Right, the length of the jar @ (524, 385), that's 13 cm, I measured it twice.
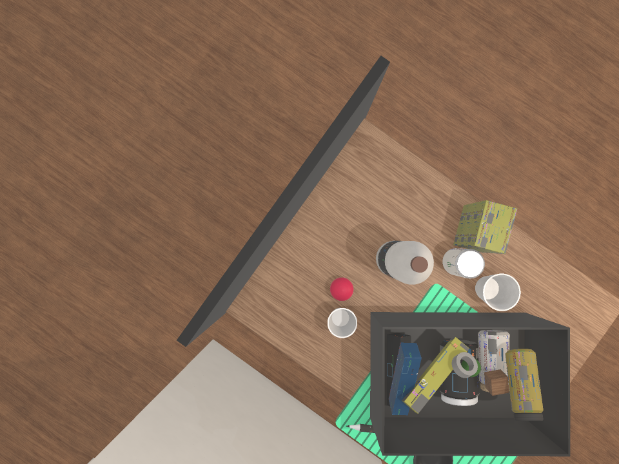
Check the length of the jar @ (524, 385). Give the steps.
True size ≈ 13.0 cm (given)
There's nothing to calculate: the length is 13.0 cm.
